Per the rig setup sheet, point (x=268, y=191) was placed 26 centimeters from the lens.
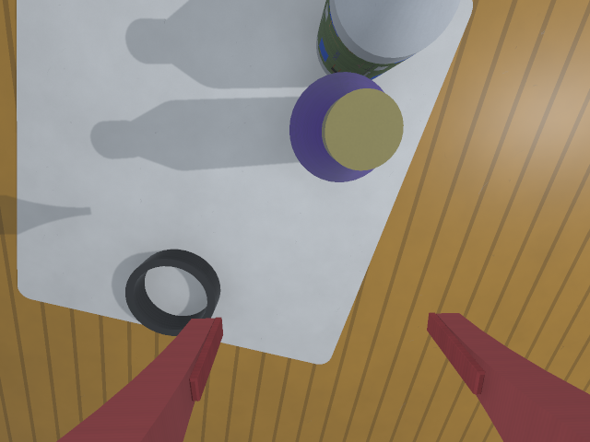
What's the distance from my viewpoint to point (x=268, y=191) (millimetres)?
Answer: 260
